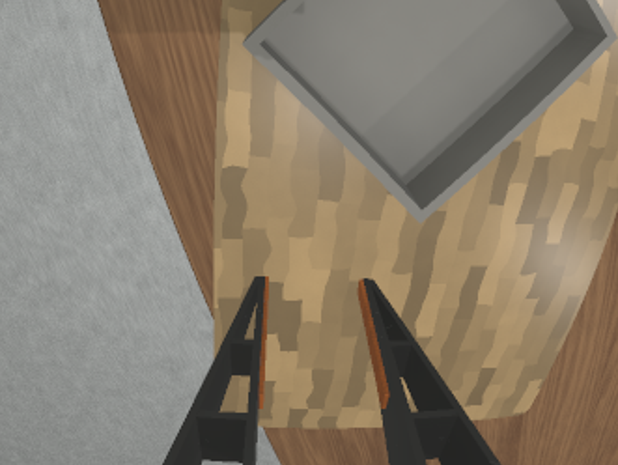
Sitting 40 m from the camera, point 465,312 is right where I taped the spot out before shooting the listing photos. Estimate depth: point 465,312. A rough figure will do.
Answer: About 40cm, going by the photo. Is 40 m a typo?
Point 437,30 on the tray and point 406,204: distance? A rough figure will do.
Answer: 11cm
